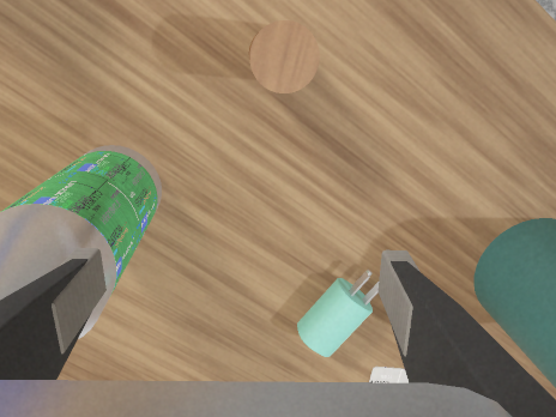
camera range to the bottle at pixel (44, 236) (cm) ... 15.2
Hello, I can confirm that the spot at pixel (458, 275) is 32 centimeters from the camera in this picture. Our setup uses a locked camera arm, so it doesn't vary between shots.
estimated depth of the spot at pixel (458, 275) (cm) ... 32
